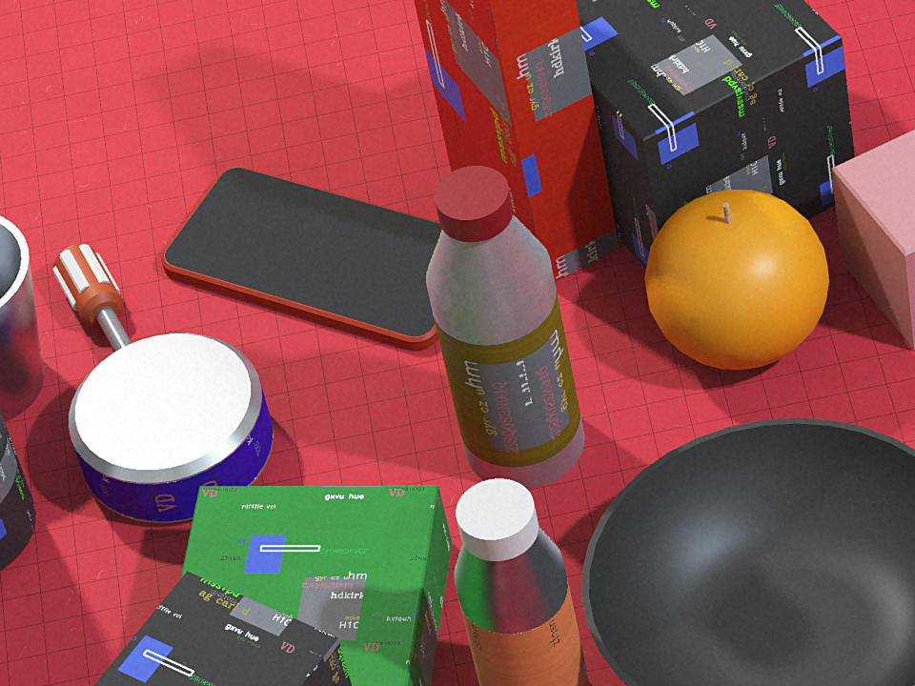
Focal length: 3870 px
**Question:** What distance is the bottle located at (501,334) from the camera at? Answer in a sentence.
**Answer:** That's 1.57 m.

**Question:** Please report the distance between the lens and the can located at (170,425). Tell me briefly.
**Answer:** Roughly 1.65 m.

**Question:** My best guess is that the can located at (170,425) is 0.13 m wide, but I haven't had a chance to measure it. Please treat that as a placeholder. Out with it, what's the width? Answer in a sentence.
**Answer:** It measures about 0.08 m.

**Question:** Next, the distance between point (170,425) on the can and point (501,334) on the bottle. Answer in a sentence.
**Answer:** I'd say 0.17 m.

